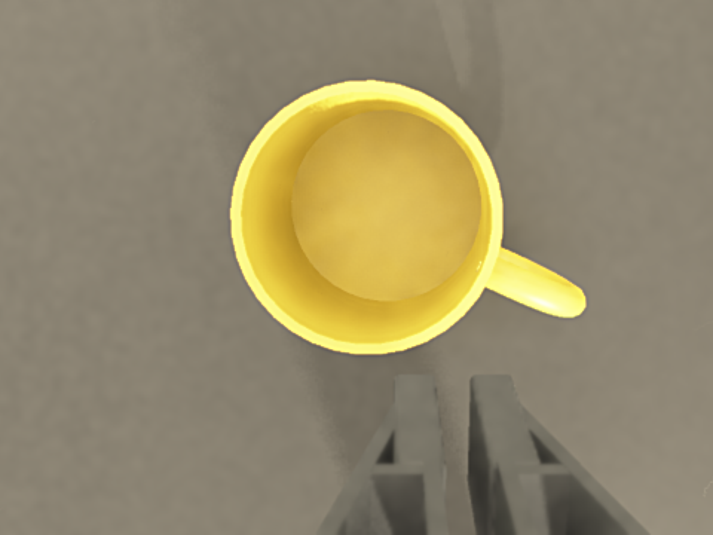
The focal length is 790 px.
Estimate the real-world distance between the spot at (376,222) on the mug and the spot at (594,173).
0.088 m.
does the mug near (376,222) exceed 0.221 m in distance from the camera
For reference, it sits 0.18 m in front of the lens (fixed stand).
No.
